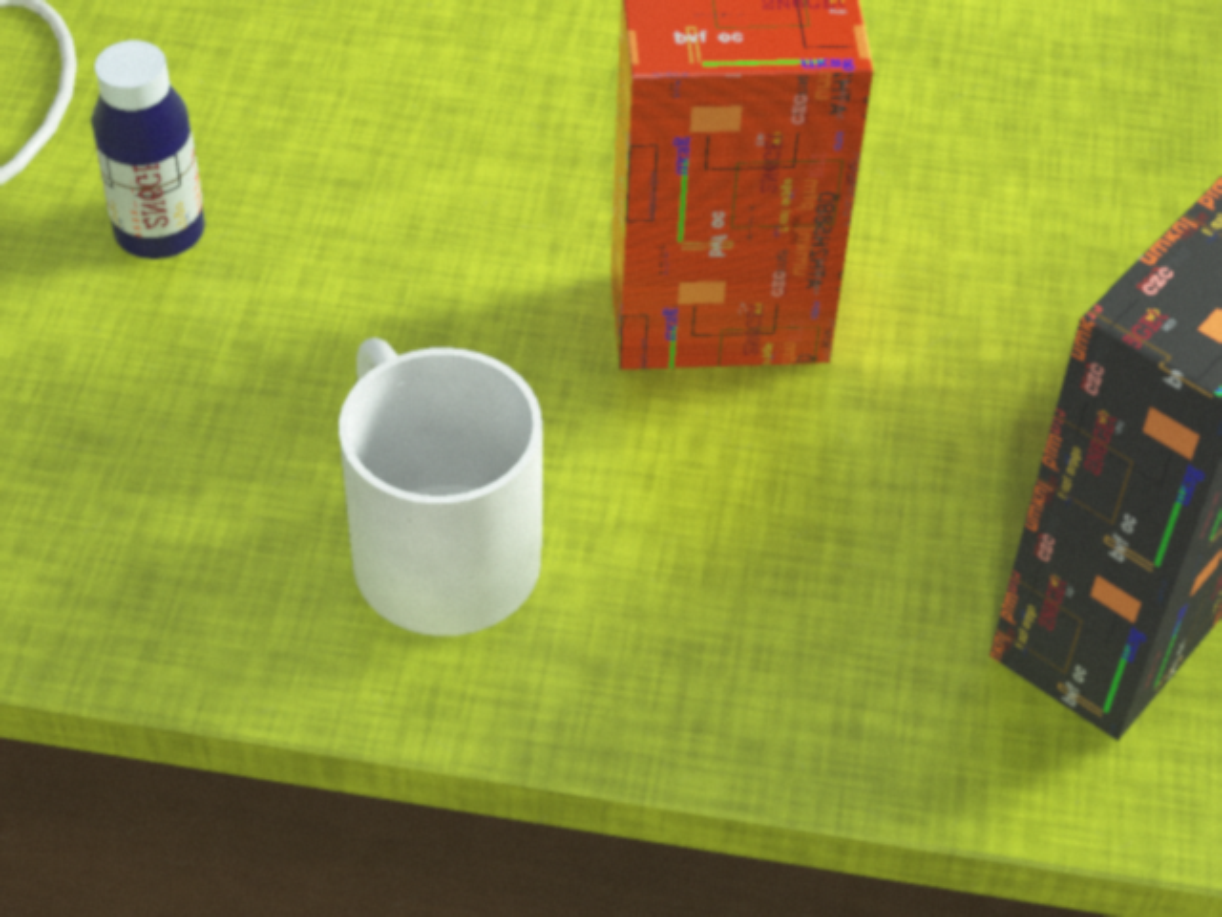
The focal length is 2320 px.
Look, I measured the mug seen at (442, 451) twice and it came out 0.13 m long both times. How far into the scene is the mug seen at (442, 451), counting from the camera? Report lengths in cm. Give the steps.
Real span = 13.0 cm (from the question)
Opposite edges: (438, 635), (442, 350)
Span in the image = √((442 − 438)² + (635 − 350)²) = 285 px
Depth = focal length × real span ÷ span in the image = 2320 × 13.0 ÷ 285 = 105.8 cm
